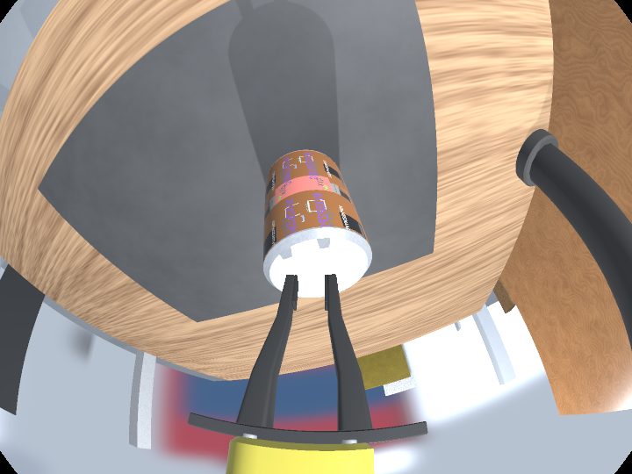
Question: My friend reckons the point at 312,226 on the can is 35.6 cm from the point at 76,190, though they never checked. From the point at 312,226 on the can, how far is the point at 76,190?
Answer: roughly 29.1 cm

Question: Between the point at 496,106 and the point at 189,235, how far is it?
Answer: roughly 38.9 cm

